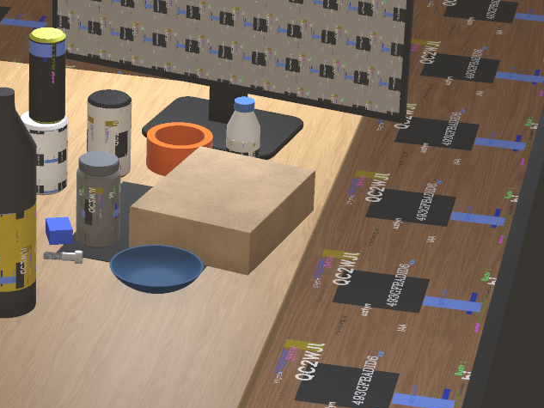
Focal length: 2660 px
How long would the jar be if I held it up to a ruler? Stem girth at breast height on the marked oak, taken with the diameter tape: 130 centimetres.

That's around 14 centimetres.

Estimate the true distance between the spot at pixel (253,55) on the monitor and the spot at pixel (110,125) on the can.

It's about 28 centimetres.

